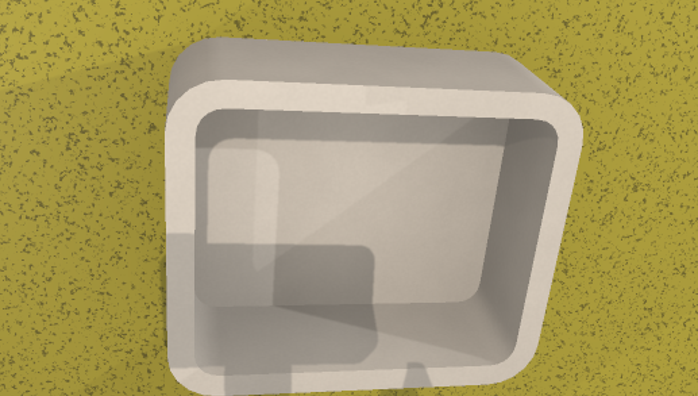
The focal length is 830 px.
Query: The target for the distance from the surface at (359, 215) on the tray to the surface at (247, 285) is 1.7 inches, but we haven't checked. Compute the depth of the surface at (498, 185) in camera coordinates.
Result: 8.5 inches
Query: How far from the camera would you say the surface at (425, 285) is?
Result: 9 inches
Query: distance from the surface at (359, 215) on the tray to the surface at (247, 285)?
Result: 1.4 inches
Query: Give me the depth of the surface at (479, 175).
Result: 8.5 inches
